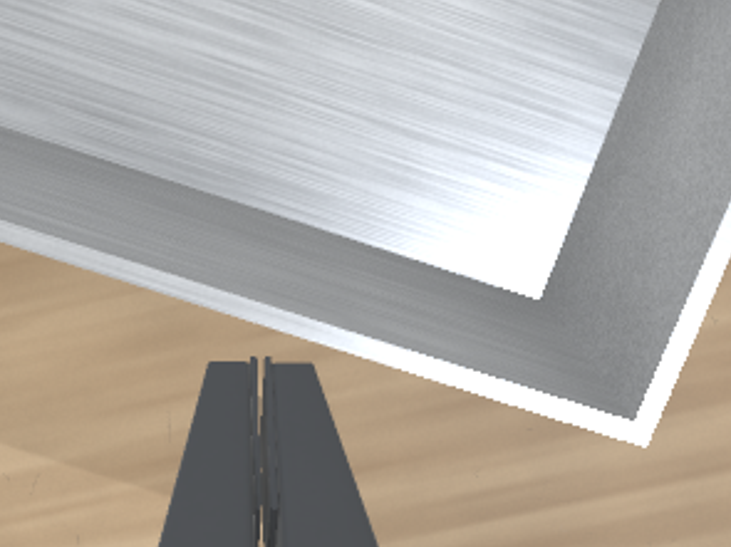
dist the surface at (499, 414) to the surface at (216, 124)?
Roughly 8.8 centimetres

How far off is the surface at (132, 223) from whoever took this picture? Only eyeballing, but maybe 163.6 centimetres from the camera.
Roughly 18.2 centimetres

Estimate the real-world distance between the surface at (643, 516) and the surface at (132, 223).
Roughly 13.7 centimetres

